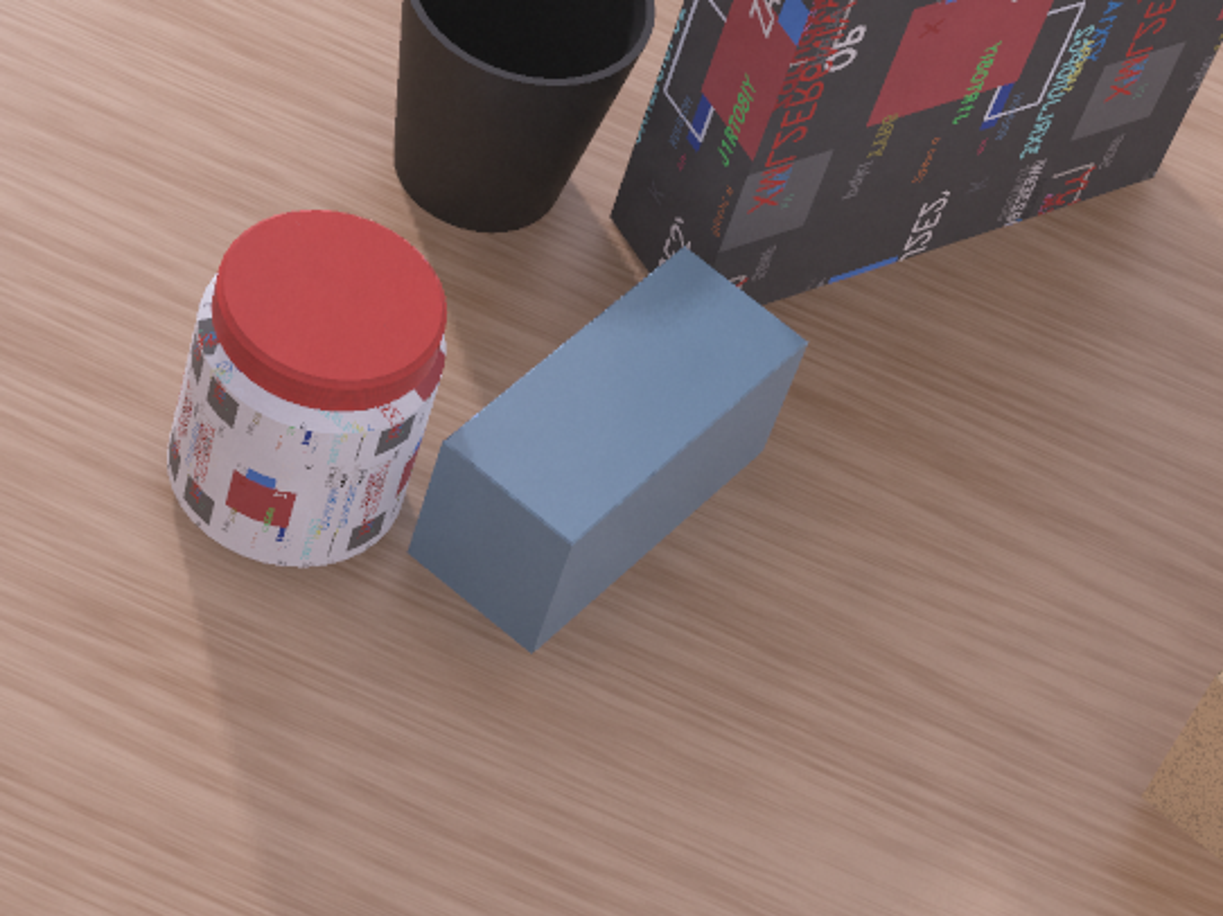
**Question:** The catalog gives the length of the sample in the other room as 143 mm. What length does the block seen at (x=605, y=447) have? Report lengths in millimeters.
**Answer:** 139 mm.

